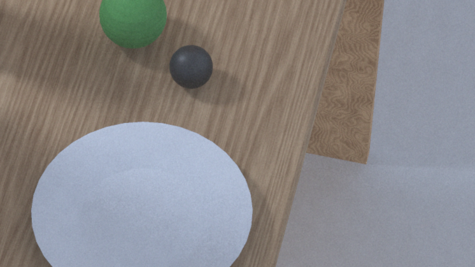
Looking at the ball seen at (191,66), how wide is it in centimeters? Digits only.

4

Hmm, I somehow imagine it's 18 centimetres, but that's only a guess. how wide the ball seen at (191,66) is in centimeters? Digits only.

4

